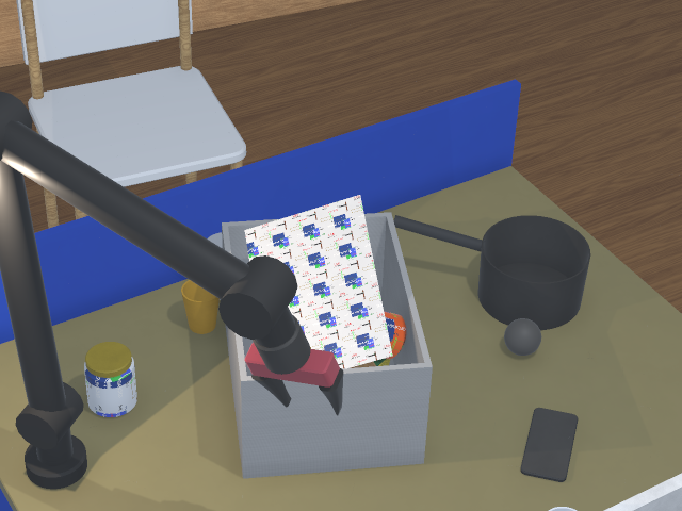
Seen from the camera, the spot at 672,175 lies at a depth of 4.27 m.
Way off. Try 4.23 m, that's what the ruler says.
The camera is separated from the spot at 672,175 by 4.23 m.
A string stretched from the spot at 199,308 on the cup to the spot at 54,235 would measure 0.28 m.
